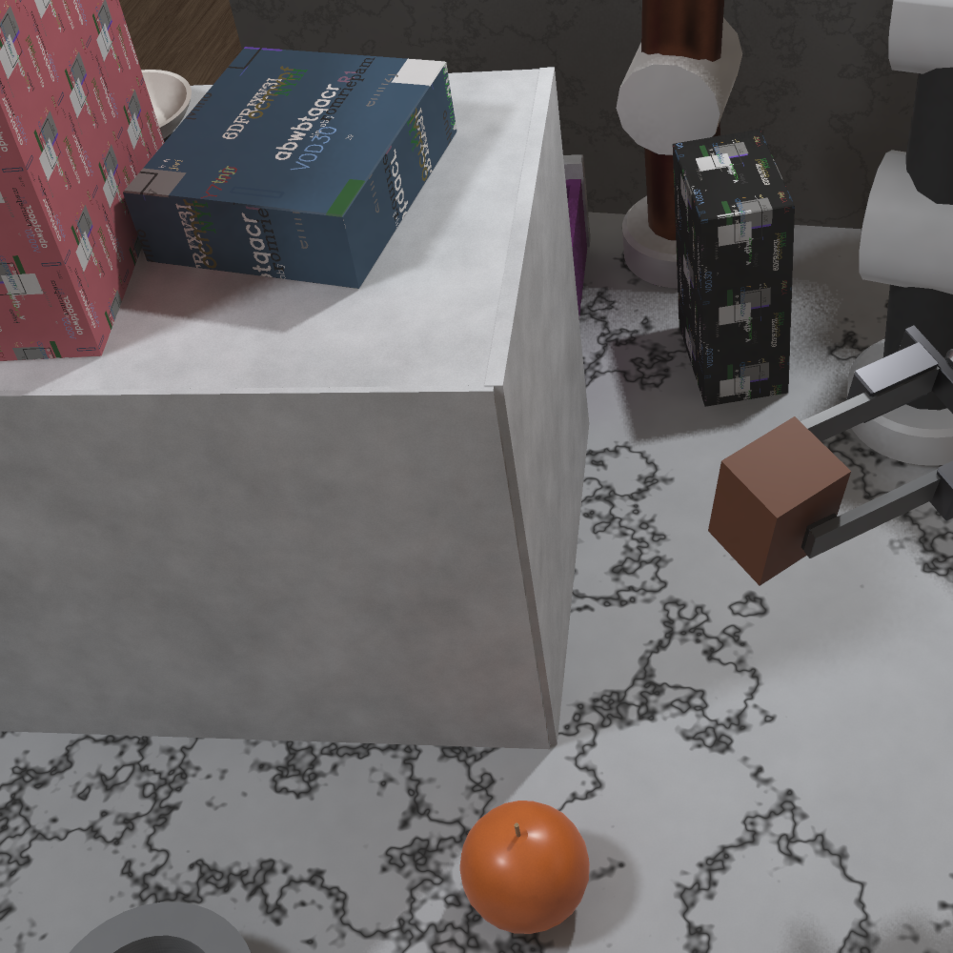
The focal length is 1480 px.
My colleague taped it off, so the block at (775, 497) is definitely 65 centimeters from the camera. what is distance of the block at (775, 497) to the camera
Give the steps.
Distance from the camera ≈ 65.0 cm (given)
No estimate is needed, so the answer is 65.0 cm.
